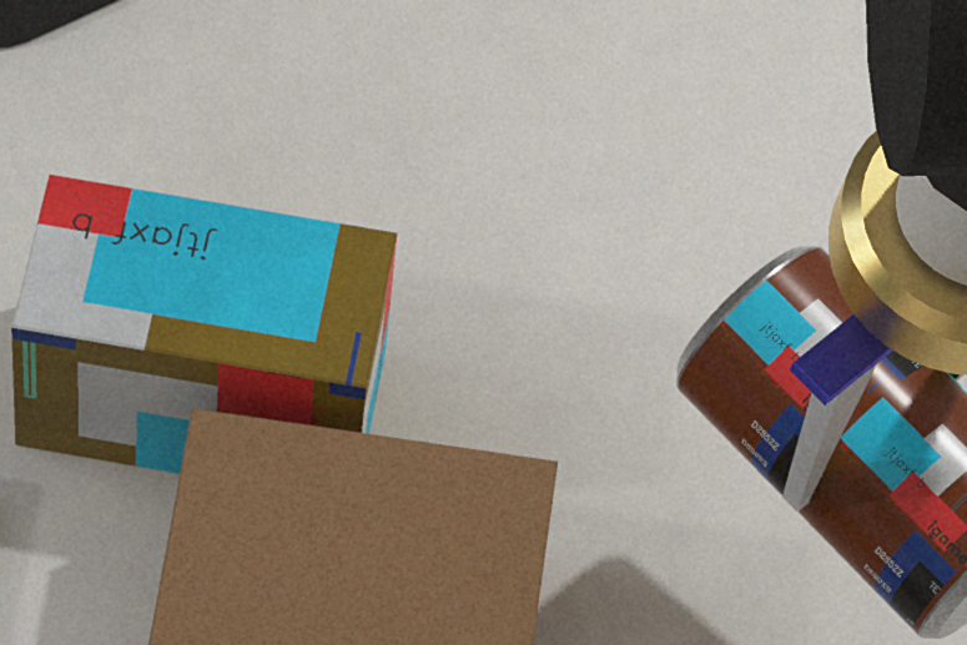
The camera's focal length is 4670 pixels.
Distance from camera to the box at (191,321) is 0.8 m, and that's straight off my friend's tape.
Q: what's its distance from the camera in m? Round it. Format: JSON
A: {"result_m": 0.8}
